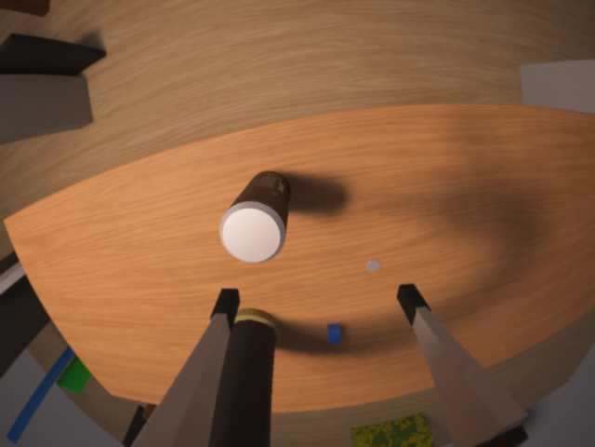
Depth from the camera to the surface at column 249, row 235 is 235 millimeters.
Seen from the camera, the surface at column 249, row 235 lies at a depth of 235 millimeters.
